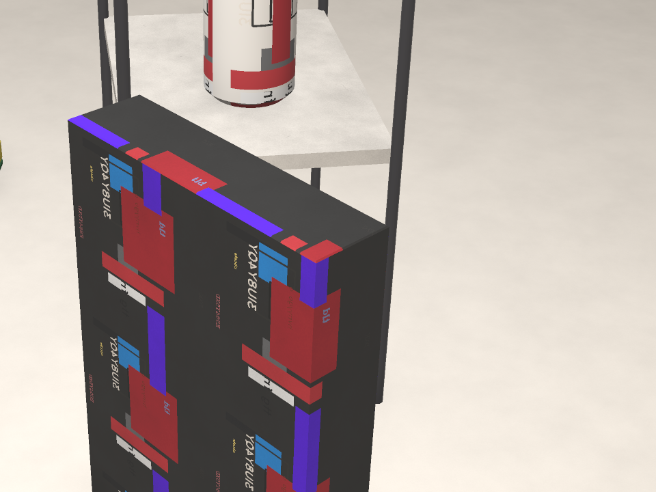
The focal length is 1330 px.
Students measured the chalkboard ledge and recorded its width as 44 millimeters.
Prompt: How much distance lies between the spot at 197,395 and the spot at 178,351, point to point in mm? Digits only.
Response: 27

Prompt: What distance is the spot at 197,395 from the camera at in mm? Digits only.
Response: 737

